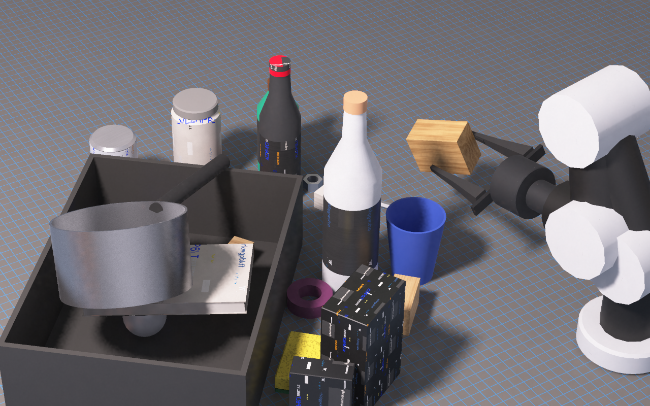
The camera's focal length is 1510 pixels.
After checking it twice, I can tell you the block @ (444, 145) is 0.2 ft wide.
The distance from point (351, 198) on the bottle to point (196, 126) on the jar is 0.9 ft.
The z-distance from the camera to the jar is 6.2 ft.
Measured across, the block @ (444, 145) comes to 0.2 ft.
